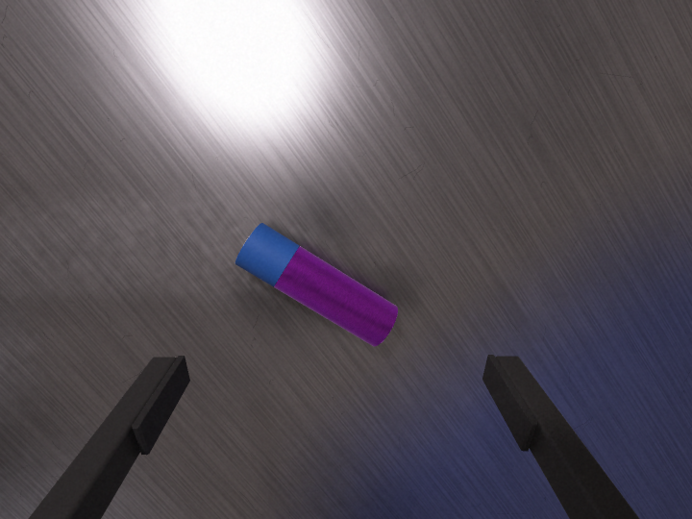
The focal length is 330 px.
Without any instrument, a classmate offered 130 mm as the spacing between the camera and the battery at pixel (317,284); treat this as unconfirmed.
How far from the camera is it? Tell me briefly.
134 mm from the camera.
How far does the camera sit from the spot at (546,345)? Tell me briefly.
Depth: 167 mm.
